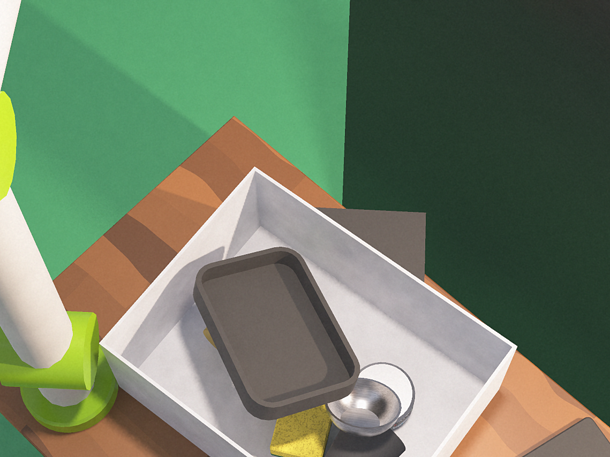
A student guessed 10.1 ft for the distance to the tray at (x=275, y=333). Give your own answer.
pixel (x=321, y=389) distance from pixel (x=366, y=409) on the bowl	0.3 ft.
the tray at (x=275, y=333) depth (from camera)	5.1 ft.
